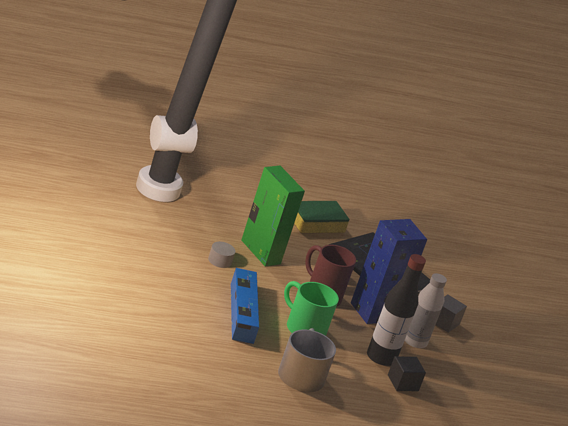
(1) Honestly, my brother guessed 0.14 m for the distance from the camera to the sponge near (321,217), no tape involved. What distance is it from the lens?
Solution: Roughly 4.04 m from the viewpoint.
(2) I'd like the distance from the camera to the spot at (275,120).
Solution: Approximately 4.41 m.
